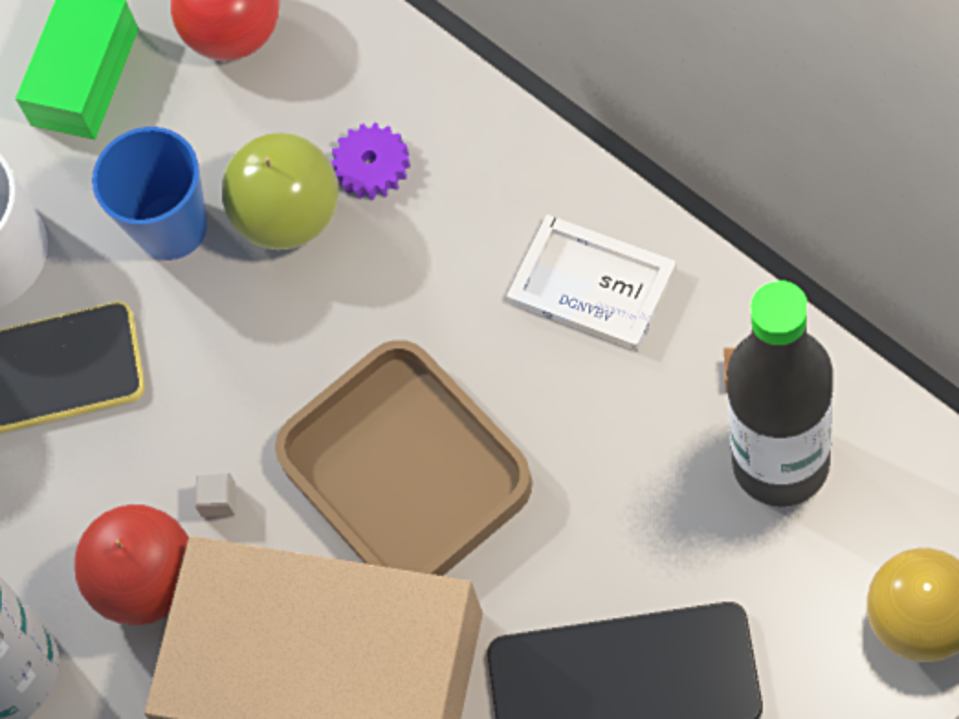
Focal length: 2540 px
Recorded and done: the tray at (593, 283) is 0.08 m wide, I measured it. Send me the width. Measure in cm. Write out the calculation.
True span ≈ 8.0 cm, as given
There's nothing to calculate: the width is 8.0 cm.
